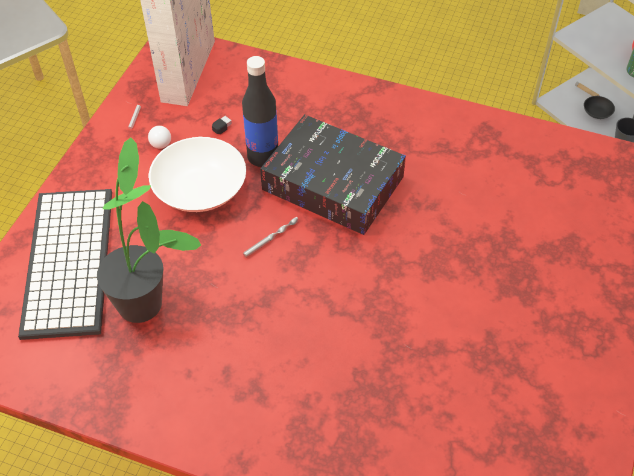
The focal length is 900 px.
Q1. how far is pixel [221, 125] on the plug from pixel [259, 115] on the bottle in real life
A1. 17 centimetres

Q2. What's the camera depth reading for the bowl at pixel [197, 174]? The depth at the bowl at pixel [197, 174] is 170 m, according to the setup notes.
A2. That 170 m doesn't fit this picture. I'd estimate 166 centimetres.

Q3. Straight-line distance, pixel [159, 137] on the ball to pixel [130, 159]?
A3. 44 centimetres

